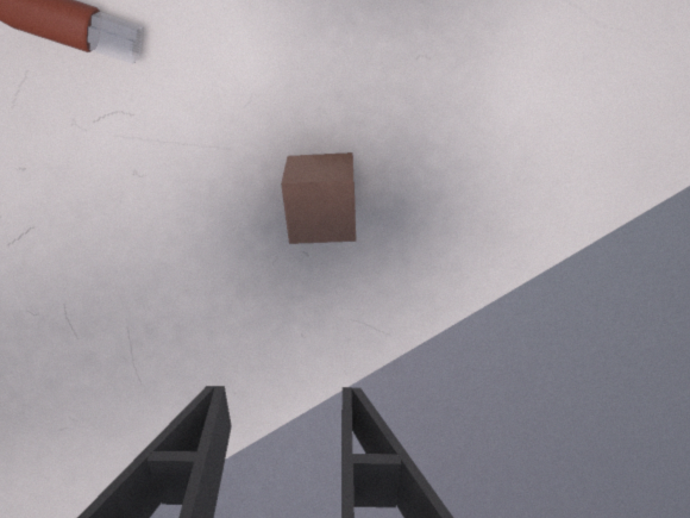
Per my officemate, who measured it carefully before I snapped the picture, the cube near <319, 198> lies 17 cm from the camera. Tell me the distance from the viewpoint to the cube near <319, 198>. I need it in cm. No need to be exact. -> 17 cm
